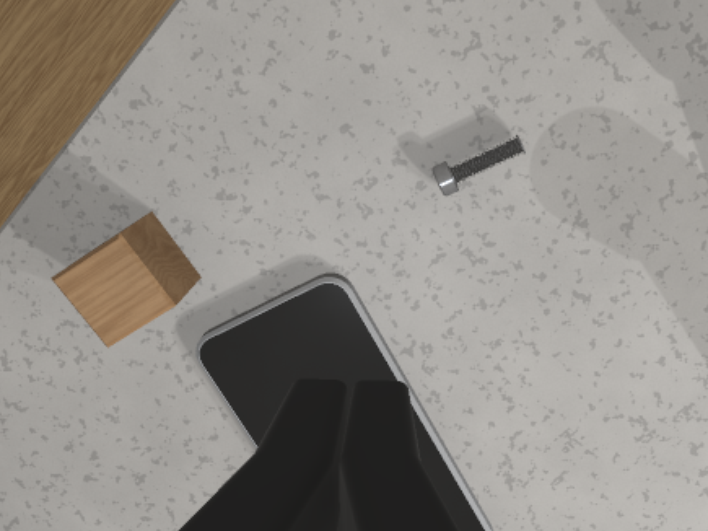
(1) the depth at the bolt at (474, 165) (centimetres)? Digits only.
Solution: 26
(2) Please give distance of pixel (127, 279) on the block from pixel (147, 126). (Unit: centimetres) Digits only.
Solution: 6
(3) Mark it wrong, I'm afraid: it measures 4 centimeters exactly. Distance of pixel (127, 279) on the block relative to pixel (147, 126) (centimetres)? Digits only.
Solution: 4
